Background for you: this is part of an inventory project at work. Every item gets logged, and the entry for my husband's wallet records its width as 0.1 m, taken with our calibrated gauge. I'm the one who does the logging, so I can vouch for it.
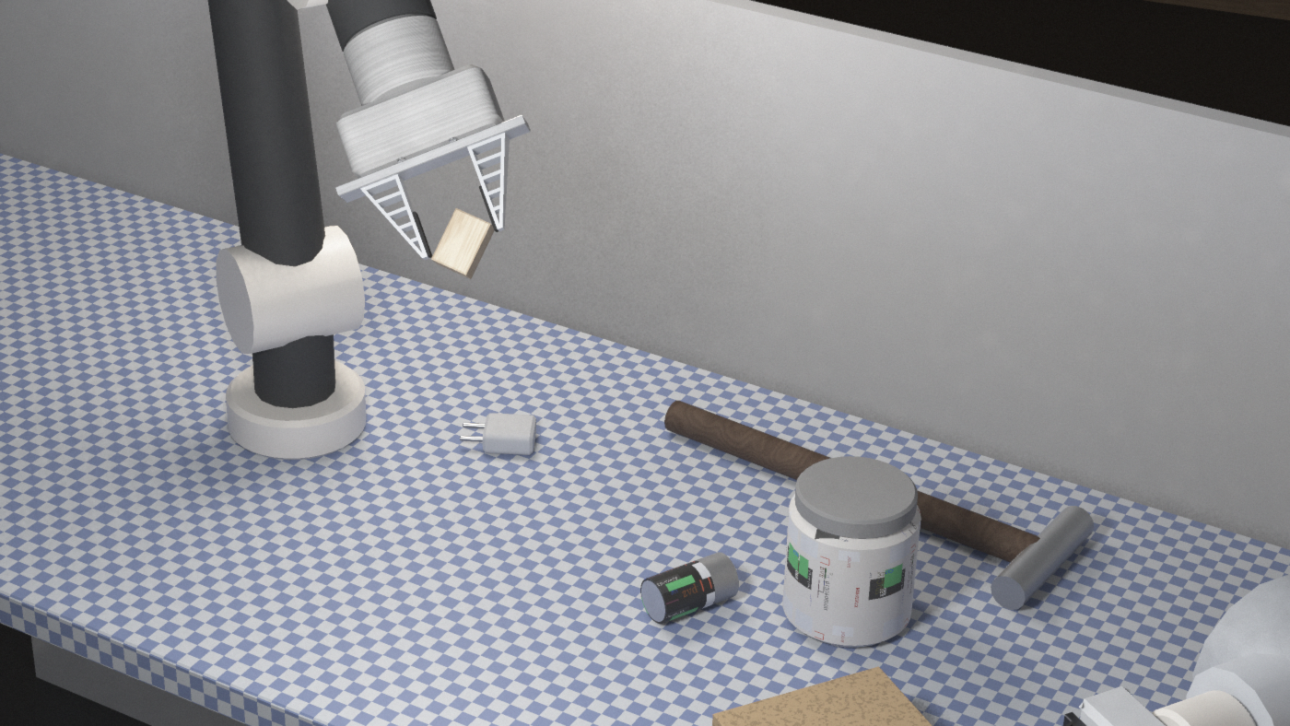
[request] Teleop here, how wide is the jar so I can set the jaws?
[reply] about 0.09 m
